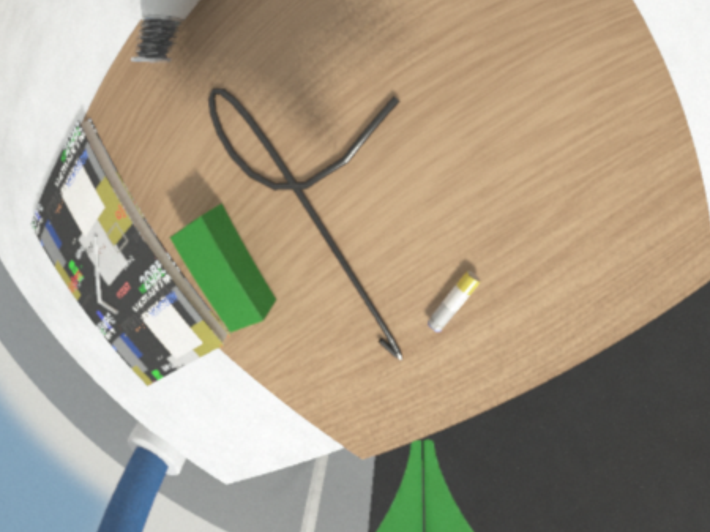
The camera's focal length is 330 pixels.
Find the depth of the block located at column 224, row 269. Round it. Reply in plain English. 19 centimetres.
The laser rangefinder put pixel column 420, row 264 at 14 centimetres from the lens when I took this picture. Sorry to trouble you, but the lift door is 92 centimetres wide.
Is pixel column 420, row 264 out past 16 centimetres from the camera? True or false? False
